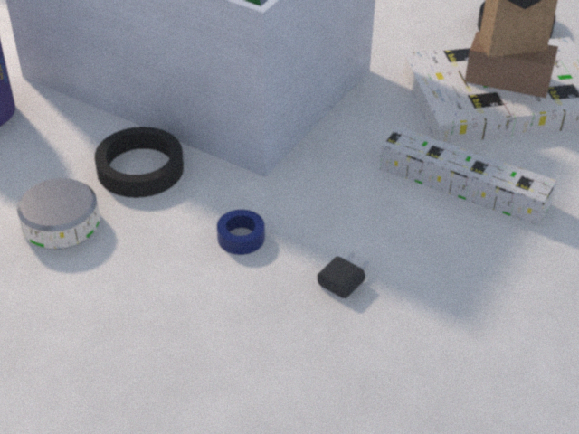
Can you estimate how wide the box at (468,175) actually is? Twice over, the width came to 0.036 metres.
0.036 metres
